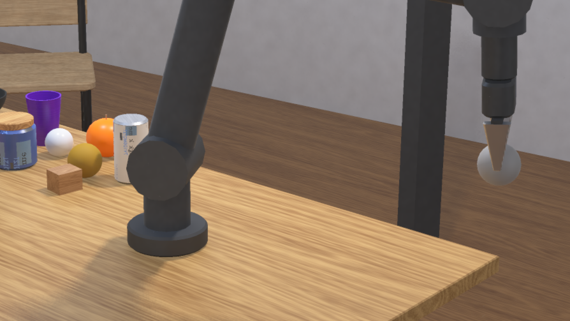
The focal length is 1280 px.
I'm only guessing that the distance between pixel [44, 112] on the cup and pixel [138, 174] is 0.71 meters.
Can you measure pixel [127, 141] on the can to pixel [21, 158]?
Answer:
0.23 meters
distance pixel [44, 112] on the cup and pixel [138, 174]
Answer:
0.59 meters
